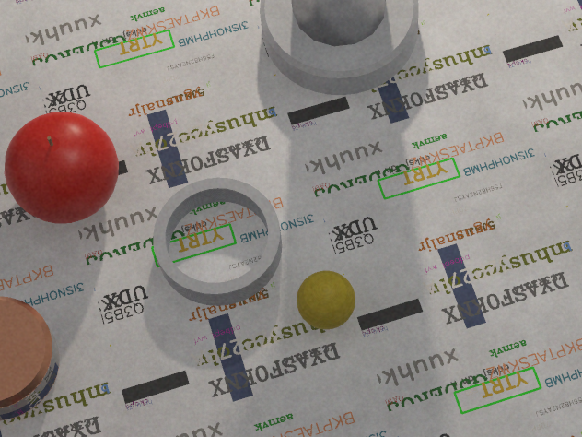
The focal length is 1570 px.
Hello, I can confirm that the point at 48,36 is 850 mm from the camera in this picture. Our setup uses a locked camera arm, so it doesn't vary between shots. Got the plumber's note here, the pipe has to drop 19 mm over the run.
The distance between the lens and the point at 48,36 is 850 mm.
